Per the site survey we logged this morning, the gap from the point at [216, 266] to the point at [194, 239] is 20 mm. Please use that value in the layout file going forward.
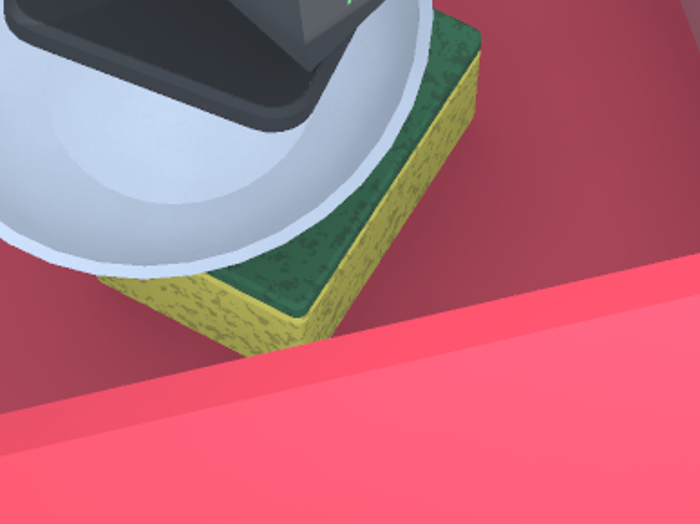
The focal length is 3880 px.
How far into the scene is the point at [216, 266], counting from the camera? 615 mm.
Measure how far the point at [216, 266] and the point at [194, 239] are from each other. Straight line: 20 mm.
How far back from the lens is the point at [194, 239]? 634 mm from the camera.
